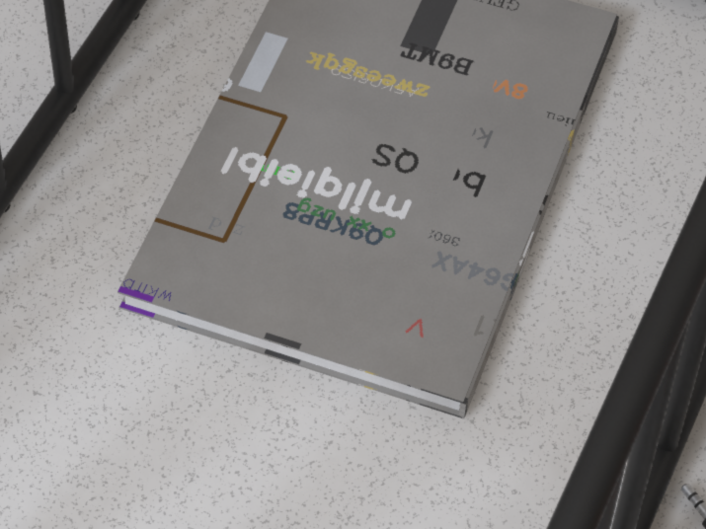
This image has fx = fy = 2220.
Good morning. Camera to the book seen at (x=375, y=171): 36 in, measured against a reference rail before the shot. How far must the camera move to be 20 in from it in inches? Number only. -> 16
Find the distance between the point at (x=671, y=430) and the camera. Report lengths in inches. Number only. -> 32.5
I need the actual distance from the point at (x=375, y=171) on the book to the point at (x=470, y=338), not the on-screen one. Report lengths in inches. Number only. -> 3.5
